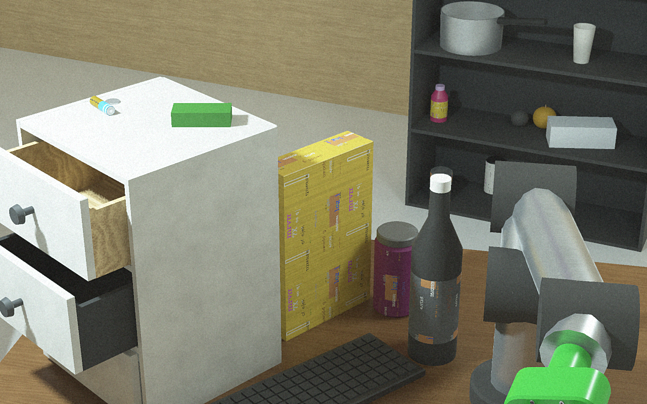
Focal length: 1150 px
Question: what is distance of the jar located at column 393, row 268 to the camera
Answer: Roughly 1.83m.

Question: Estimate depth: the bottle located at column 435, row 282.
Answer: It's about 1.69m away.

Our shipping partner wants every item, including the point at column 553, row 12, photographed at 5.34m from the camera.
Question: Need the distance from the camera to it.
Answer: 3.64m.

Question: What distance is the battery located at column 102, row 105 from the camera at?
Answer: 1.63m from the camera.

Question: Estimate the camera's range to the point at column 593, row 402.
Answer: I'd estimate 1.25m.

